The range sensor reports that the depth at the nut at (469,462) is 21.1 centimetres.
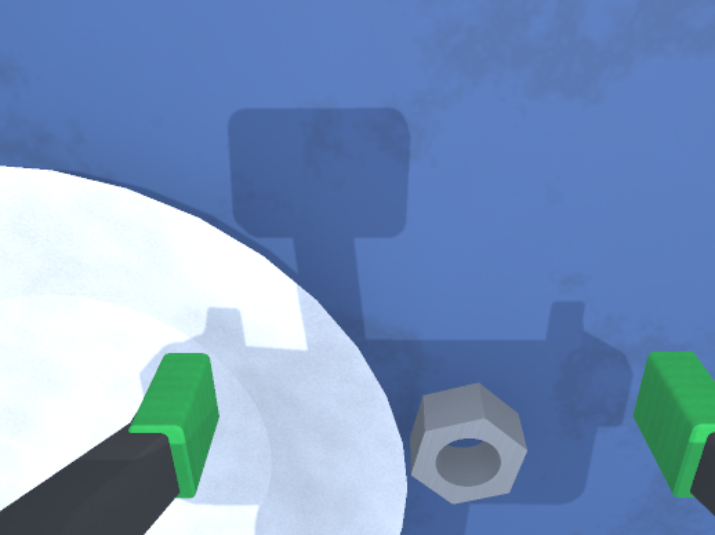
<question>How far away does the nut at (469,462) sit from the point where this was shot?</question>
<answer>21.1 centimetres</answer>
